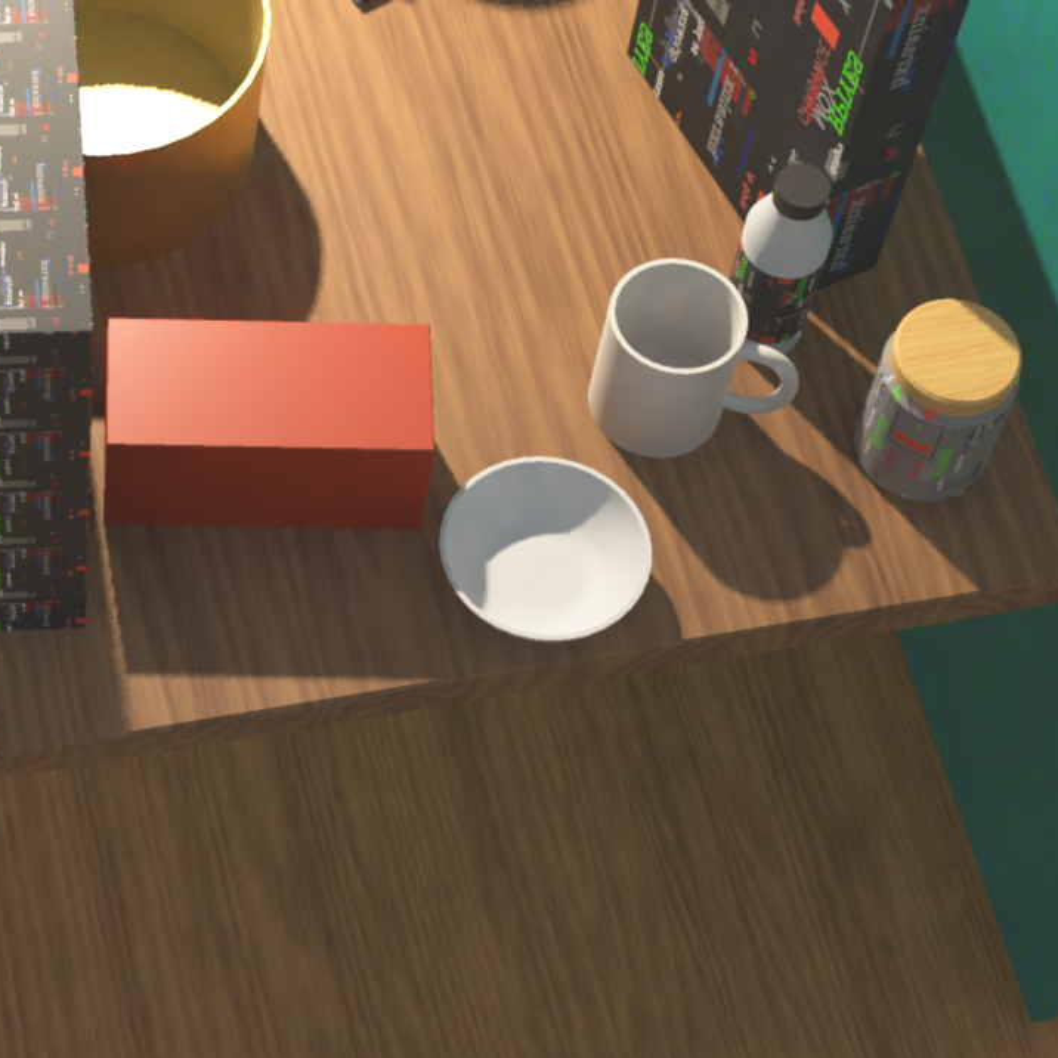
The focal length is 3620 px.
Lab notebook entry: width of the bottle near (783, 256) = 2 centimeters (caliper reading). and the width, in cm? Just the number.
2
